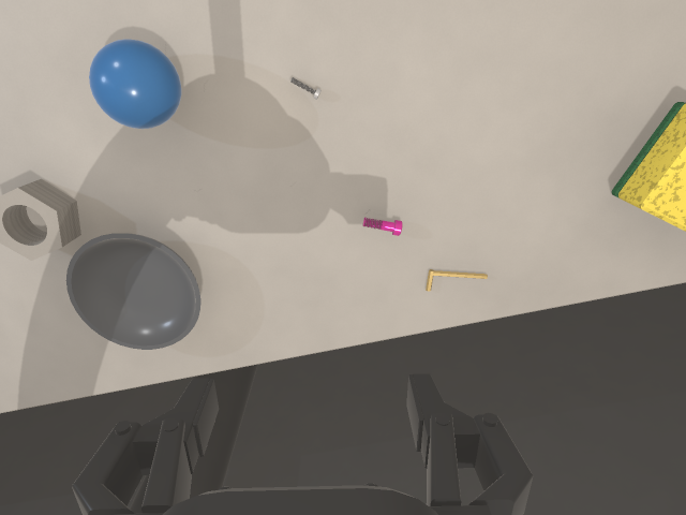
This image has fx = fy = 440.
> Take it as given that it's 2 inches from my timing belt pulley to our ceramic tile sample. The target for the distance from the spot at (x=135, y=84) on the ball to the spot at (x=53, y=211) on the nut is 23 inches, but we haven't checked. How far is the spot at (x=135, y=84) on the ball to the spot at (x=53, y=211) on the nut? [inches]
3.8
